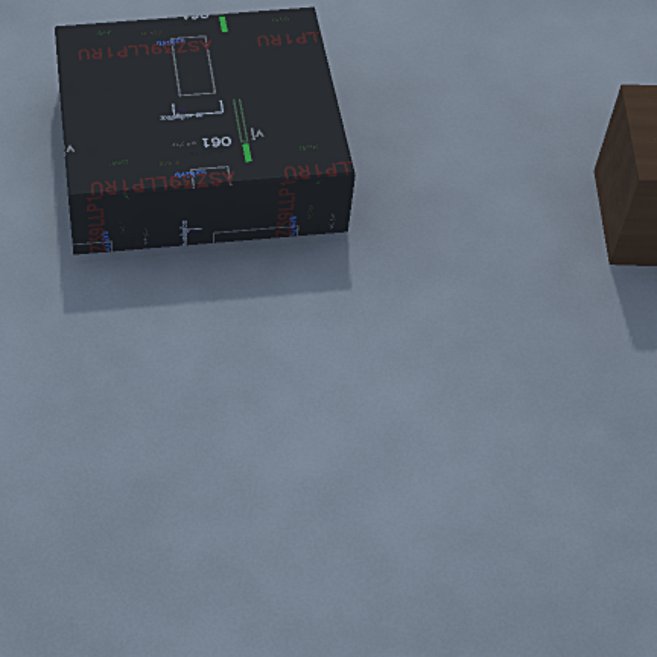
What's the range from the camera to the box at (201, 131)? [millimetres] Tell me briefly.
Somewhere near 451 millimeters.
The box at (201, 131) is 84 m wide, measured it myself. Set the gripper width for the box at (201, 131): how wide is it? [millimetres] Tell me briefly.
About 84 millimeters, going by the photo. Is 84 m a typo?
